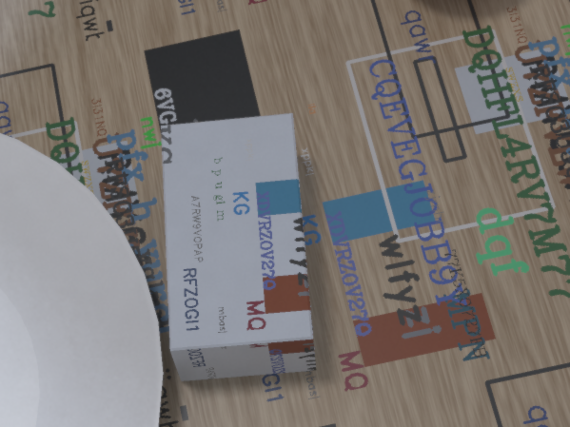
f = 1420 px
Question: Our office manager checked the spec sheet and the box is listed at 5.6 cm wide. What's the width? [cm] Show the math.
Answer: Actual size ≈ 5.6 cm (from the question)
So the width is 5.6 cm.
